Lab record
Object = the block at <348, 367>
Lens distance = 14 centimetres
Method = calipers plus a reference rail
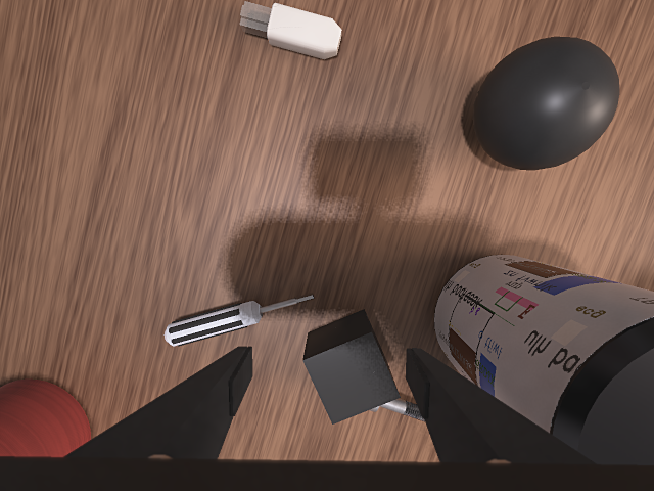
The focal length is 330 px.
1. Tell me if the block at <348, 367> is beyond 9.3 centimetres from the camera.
yes
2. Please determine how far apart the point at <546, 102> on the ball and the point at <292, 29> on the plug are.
roughly 10.5 centimetres
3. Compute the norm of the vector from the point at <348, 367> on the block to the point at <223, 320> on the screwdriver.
roughly 6.4 centimetres
